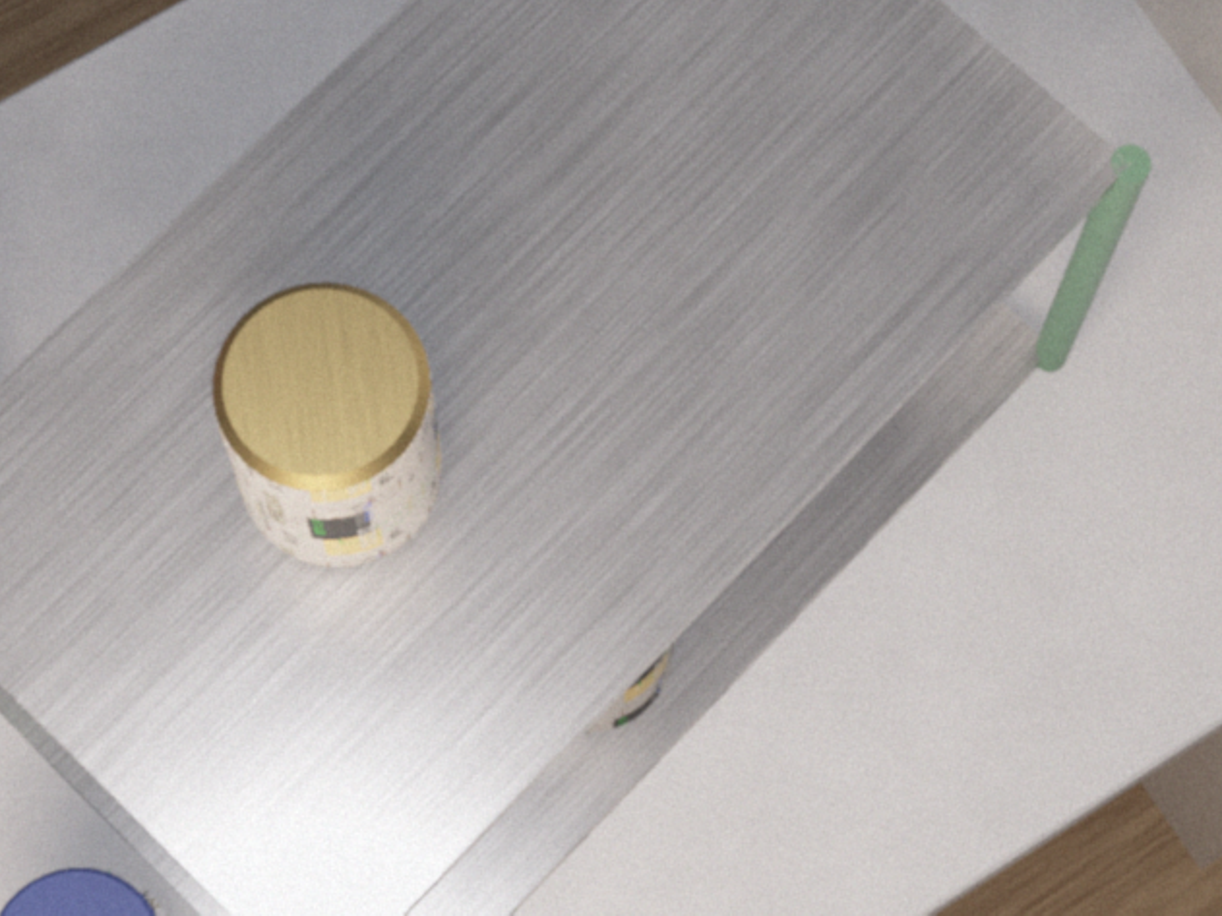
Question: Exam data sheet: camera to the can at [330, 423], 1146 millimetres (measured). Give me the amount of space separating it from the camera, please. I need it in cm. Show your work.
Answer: Distance from the camera = 114.6 cm (as stated)
No estimate is needed, so the answer is 114.6 cm.
